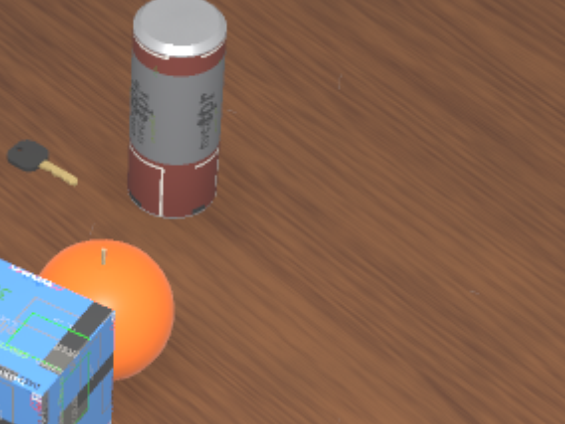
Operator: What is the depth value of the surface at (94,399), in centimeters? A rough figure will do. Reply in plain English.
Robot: In camera coordinates, the surface at (94,399) has a depth of 150 cm.
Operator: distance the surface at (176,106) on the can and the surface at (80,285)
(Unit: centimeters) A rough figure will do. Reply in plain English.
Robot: Going straight from the surface at (176,106) on the can to the surface at (80,285) covers 14 cm.
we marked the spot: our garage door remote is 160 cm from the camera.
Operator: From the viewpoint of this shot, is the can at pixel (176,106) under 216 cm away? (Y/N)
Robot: Y
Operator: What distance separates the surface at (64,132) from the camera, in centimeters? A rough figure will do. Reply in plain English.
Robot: The range from the camera to the surface at (64,132) is 186 cm.
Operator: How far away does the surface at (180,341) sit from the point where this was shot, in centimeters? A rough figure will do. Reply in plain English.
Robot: Measured from the camera, the surface at (180,341) is 174 cm away.
